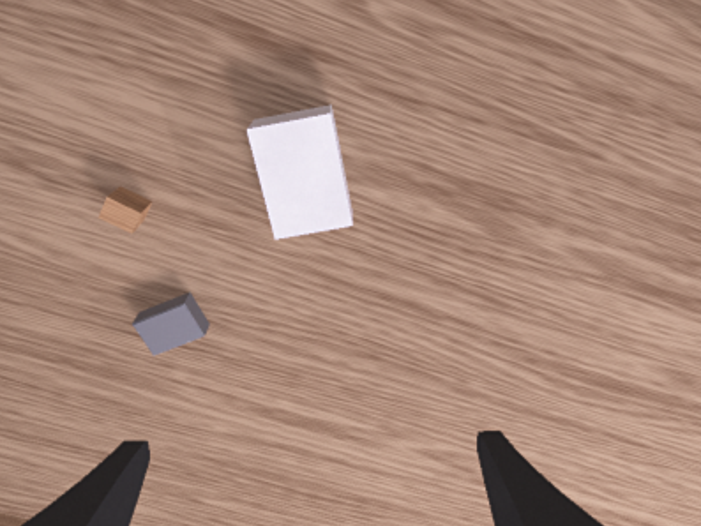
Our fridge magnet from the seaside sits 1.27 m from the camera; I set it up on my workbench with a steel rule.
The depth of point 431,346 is 0.531 m.
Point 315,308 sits 0.513 m from the camera.
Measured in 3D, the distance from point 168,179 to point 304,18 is 0.166 m.
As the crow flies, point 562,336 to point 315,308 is 0.229 m.
